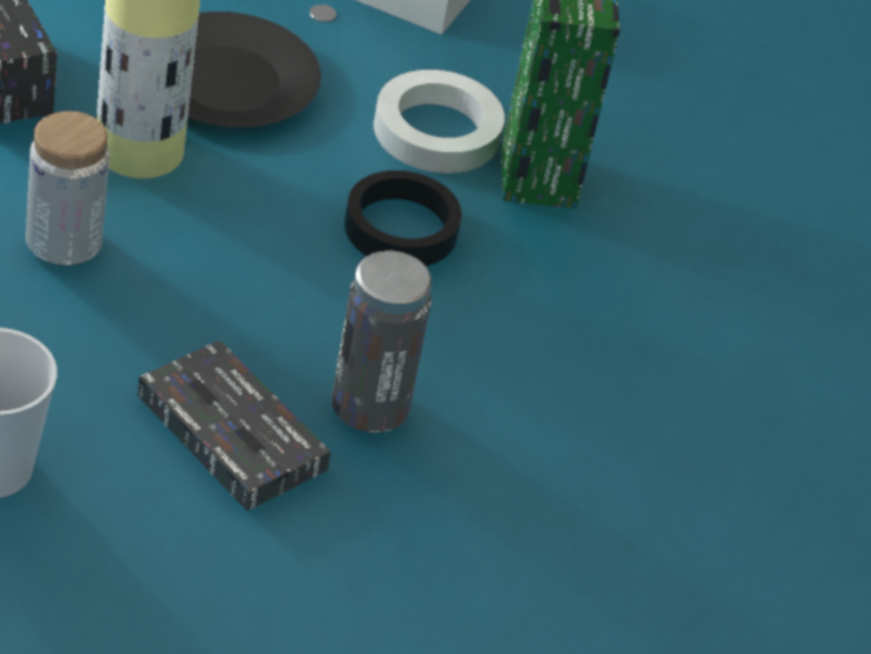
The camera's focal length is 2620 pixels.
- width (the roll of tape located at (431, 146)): 0.11m
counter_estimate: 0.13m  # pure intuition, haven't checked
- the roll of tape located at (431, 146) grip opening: 0.11m
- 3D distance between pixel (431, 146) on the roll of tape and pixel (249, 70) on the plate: 0.19m
